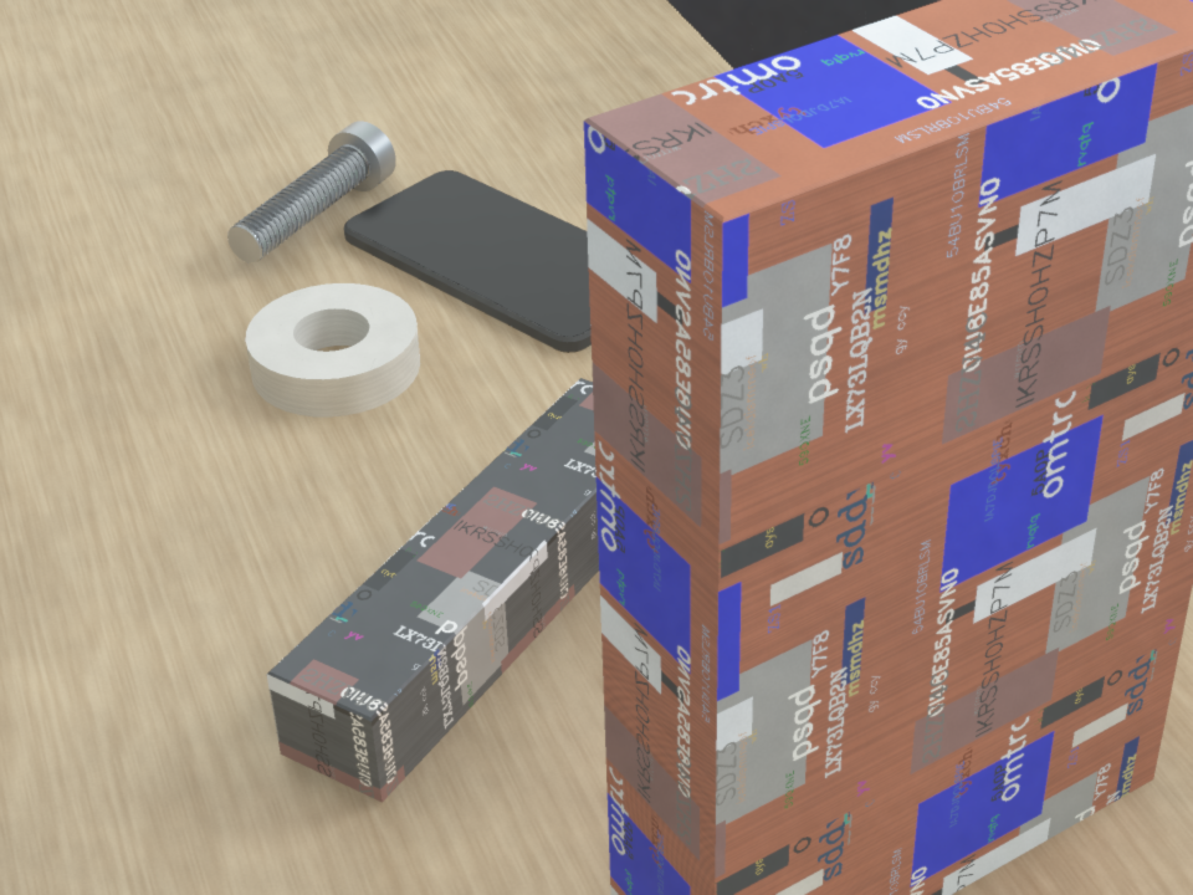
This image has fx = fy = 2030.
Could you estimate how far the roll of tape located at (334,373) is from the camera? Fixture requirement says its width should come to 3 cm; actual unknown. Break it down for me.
True span ≈ 7.0 cm
Edges: (248, 362), (418, 338)
Span in the image = sqrt((418 - 248)^2 + (362 - 338)^2) = 172 px
Depth = focal length * true span / span in the image = 2030 * 7.0 / 172 = 82.6 cm
